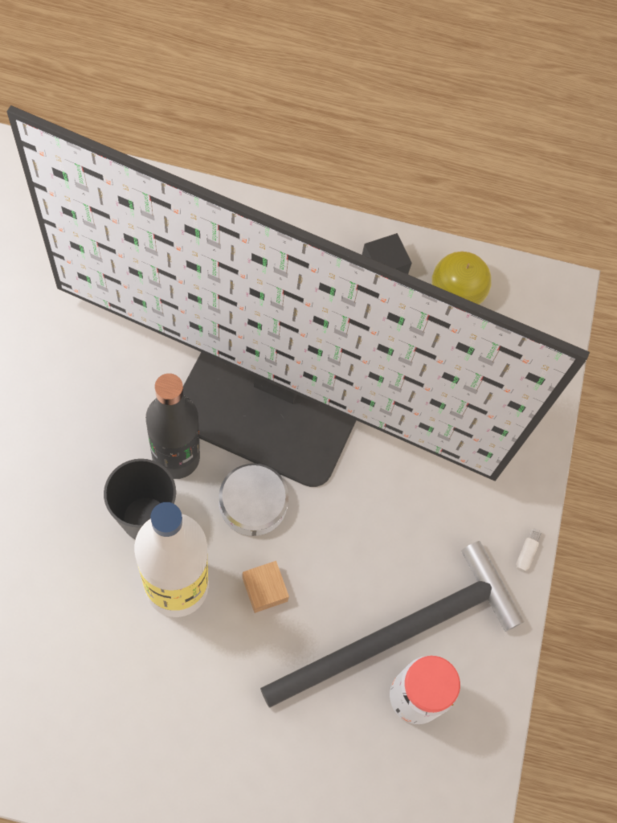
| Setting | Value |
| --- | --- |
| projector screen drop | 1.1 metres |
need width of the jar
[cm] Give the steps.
Depth ≈ 123.3 cm
Edge pixels: (404, 669), (446, 711)
Span in the image = √((446 - 404)² + (711 - 669)²) = 59 px
Focal length ≈ 1130 px
Real span = depth × span in the image / focal length = 123.3 × 59 / 1130 = 6.4 cm
